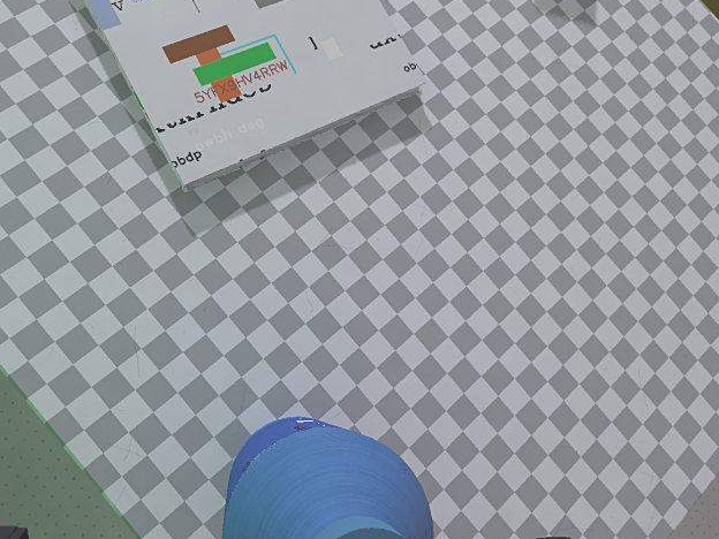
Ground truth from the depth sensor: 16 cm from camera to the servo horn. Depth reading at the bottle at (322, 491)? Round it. 16 cm.
